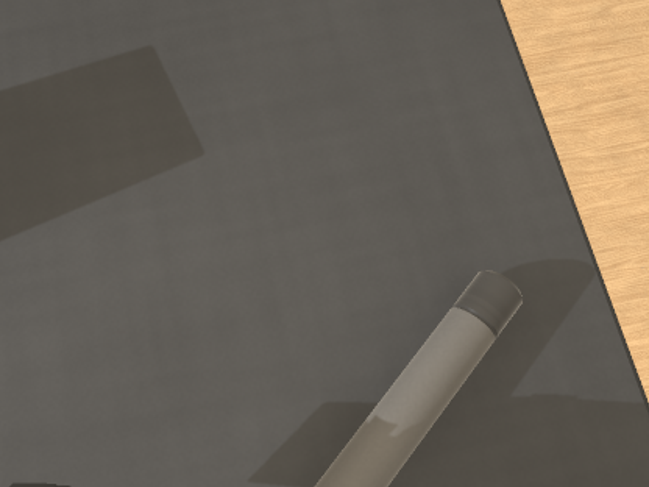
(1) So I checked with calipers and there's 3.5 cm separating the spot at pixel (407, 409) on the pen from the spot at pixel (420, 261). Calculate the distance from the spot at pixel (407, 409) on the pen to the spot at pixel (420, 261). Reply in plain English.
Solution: Based on your figure, 3.5 cm.
